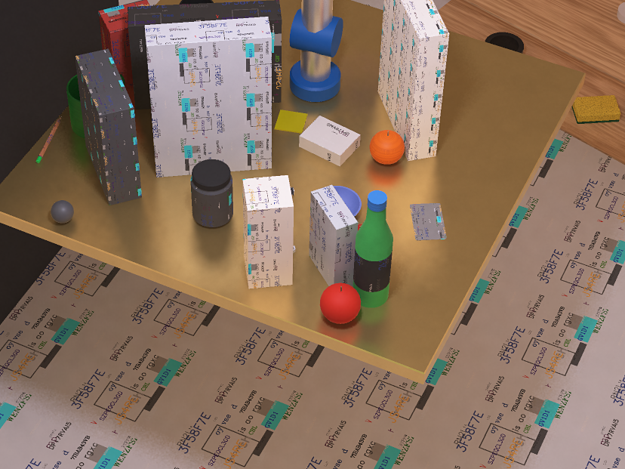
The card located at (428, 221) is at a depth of 8.7 ft.
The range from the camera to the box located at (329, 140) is 9.1 ft.
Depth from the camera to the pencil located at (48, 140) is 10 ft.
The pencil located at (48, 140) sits 10 ft from the camera.
